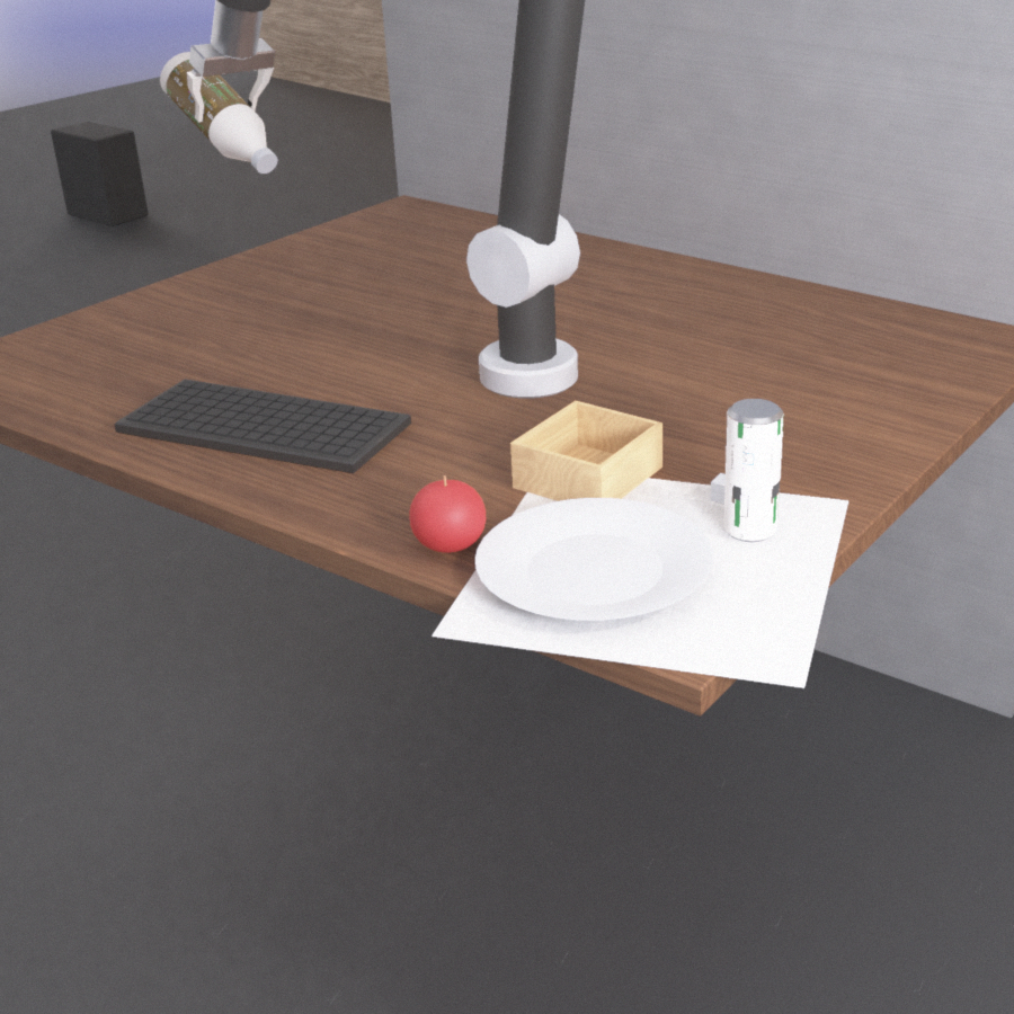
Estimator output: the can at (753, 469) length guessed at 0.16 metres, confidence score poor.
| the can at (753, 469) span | 0.14 metres |
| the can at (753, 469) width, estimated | 0.05 metres |
